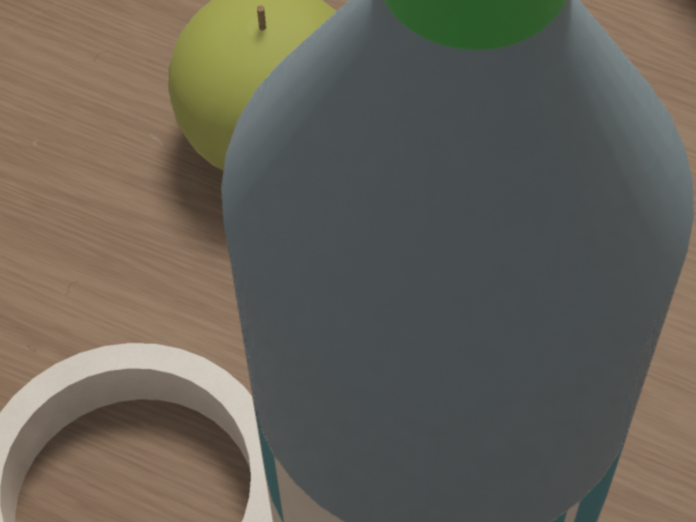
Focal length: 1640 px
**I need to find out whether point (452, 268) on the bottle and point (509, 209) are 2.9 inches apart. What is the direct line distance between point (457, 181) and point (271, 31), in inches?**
From point (457, 181) to point (271, 31) it is 11.2 inches.

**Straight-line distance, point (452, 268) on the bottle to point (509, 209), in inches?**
From point (452, 268) on the bottle to point (509, 209) it is 0.6 inches.

